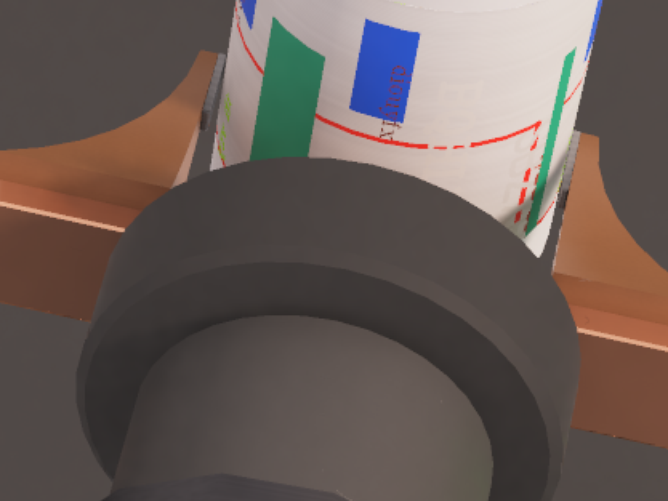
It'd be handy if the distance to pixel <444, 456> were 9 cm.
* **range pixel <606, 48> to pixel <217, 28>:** 9 cm
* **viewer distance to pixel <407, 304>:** 81 cm
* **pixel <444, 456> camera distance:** 80 cm
